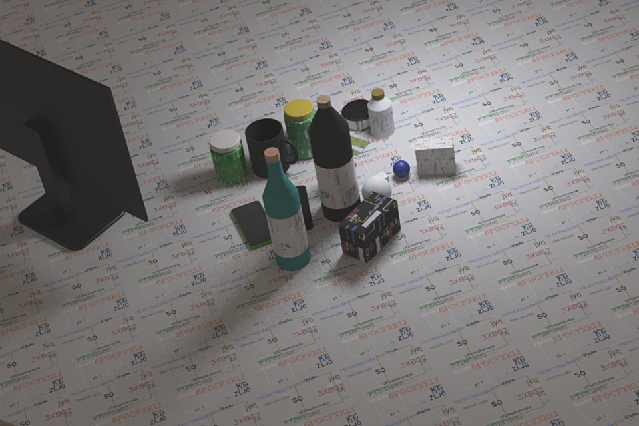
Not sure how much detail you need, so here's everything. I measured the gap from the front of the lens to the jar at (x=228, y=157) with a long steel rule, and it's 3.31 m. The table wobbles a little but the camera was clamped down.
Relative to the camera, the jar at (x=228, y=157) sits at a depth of 3.31 m.
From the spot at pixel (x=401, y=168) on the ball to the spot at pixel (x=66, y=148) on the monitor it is 0.74 m.
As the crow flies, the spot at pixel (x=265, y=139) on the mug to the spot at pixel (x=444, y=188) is 0.44 m.
